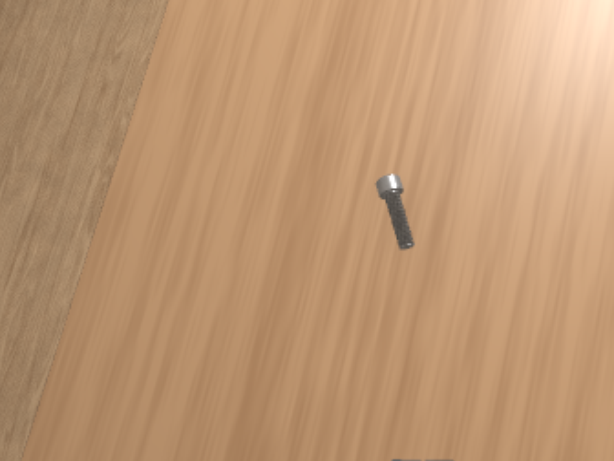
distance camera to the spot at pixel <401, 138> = 321 mm
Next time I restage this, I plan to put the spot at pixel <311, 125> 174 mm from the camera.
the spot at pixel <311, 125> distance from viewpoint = 339 mm
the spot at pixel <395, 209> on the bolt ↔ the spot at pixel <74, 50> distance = 1439 mm
